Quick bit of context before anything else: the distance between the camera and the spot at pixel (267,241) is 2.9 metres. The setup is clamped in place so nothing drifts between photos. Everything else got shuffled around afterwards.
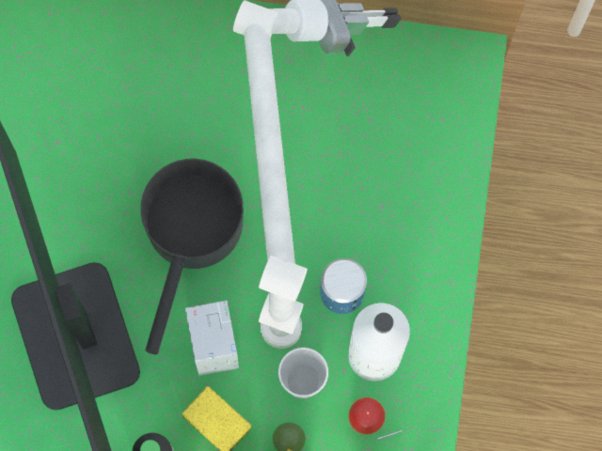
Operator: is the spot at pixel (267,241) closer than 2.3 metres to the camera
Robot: No.
